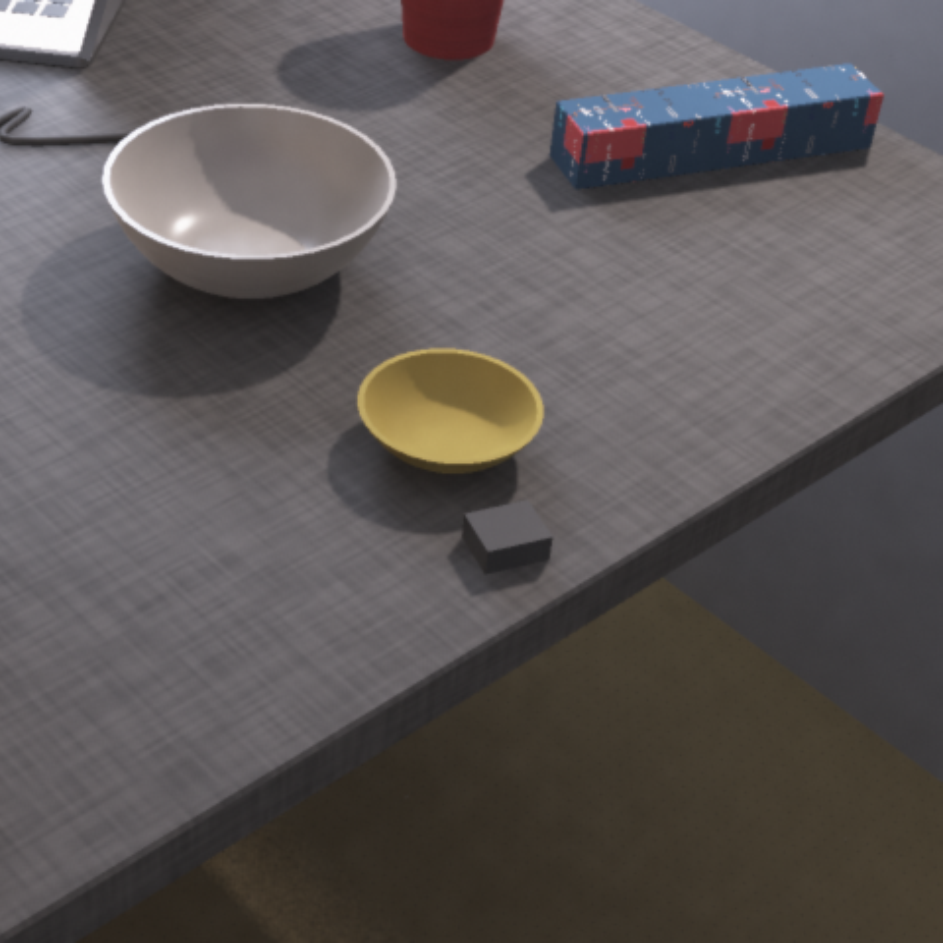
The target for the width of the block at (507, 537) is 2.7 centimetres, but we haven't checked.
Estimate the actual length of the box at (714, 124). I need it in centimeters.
19.8 centimetres
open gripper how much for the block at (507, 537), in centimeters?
3.5 centimetres
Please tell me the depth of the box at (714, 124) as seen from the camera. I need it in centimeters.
109.8 centimetres
